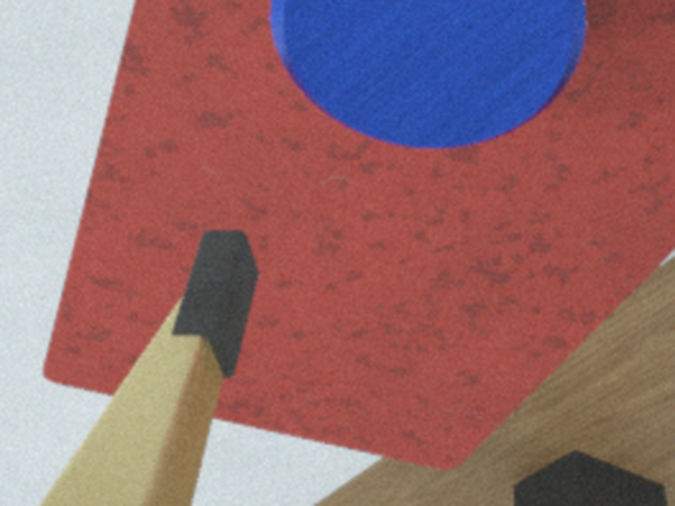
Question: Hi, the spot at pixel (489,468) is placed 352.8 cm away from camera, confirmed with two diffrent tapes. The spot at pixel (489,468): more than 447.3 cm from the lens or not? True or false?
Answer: False

